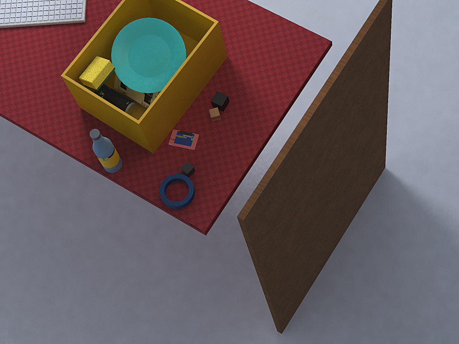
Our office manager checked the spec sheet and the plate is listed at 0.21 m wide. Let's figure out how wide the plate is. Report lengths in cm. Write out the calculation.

Real span ≈ 21.0 cm, as given
No estimate is needed, so the answer is 21.0 cm.
